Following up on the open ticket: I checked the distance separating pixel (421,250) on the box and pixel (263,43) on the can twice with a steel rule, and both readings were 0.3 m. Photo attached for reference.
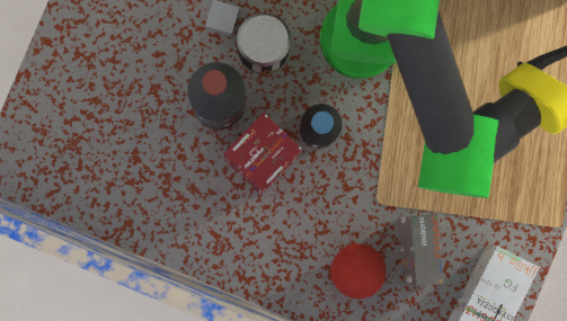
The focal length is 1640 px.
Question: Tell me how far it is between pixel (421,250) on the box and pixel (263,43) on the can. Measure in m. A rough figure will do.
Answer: 0.3 m

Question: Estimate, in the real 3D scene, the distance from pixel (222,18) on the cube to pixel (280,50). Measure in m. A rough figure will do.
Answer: approximately 0.1 m

